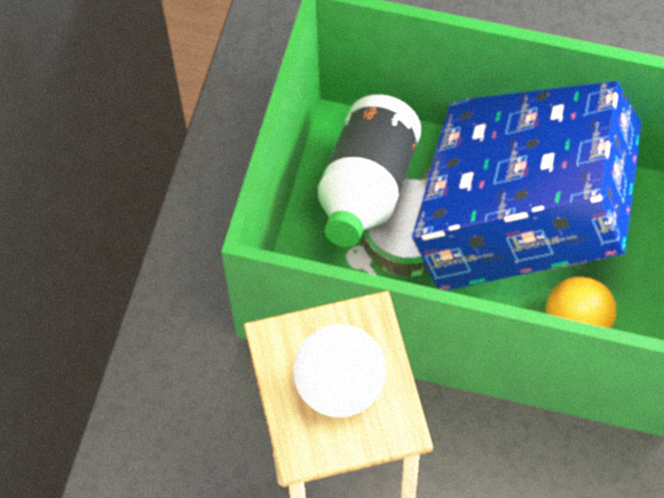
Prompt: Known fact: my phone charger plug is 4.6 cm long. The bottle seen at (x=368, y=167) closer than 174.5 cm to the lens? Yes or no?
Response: yes

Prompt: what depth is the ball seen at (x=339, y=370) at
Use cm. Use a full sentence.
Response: The camera is separated from the ball seen at (x=339, y=370) by 101.6 cm.

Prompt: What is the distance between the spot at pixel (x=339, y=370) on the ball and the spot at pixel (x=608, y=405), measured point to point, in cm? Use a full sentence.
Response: The direct distance between the spot at pixel (x=339, y=370) on the ball and the spot at pixel (x=608, y=405) works out to 40.7 cm.

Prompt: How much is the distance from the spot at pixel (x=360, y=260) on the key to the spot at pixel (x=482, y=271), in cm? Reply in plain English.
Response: Straight-line distance, the spot at pixel (x=360, y=260) on the key to the spot at pixel (x=482, y=271): 15.9 cm.

